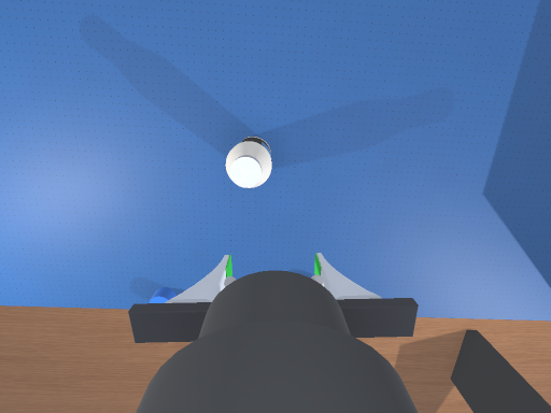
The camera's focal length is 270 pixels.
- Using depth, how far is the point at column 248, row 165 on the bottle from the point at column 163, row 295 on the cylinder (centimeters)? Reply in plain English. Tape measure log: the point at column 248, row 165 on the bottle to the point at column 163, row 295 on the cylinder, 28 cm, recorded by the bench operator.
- Based on your figure, 28 cm.
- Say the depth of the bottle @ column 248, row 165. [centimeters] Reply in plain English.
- The depth is 25.6 cm.
